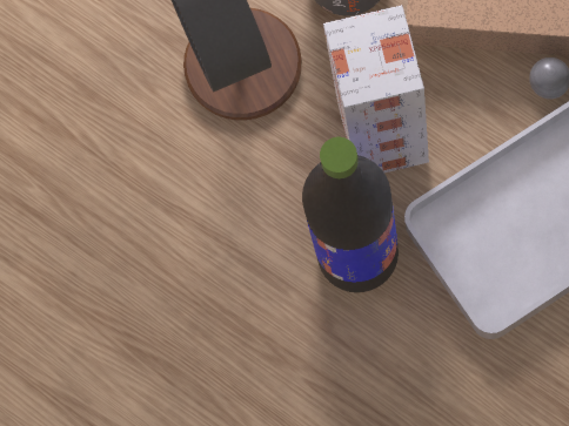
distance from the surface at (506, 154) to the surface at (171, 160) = 1 foot.
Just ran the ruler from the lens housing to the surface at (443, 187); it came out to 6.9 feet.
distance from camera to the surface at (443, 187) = 6.9 feet.
